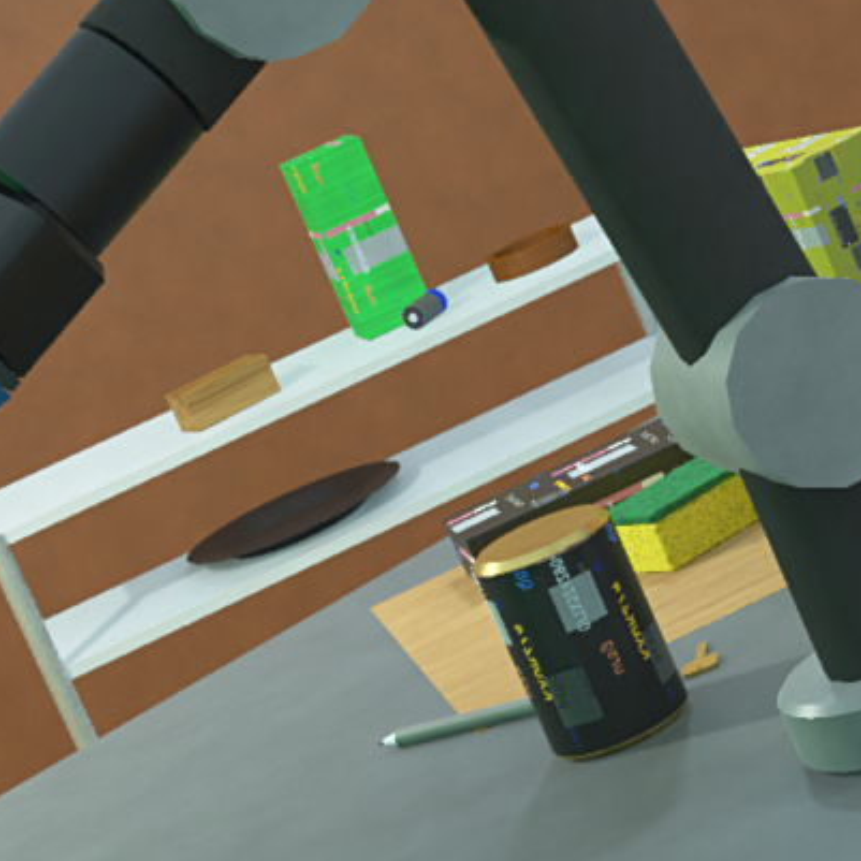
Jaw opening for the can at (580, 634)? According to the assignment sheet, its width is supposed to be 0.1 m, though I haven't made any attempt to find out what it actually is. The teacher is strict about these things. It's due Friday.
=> 0.07 m
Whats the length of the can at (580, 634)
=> 0.12 m
